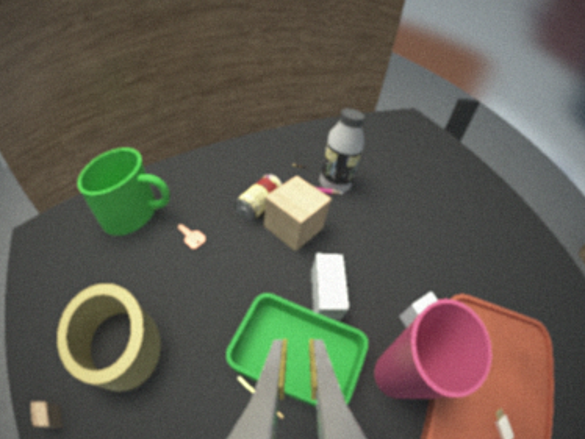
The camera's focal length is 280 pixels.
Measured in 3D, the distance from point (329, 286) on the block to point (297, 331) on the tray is 0.06 m.
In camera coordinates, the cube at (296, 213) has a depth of 0.29 m.
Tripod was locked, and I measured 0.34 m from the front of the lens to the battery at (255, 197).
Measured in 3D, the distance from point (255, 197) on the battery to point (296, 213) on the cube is 0.07 m.
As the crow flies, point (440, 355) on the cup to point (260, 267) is 0.22 m.
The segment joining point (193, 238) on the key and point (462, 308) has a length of 0.3 m.
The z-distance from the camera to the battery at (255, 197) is 0.34 m.
